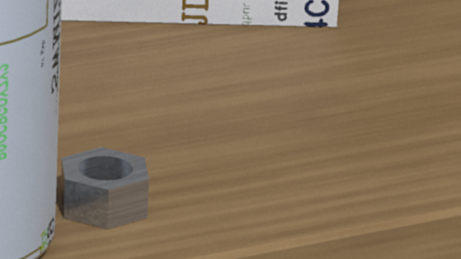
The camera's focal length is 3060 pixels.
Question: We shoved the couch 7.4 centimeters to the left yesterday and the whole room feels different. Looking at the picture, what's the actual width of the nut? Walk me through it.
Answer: Distance from the camera: about 93.1 cm
Endpoints: (61, 188), (148, 188)
Apparent span = 148 - 61 = 87 px
True span = distance from the camera * apparent span / focal length = 93.1 * 87 / 3060 = 2.6 cm
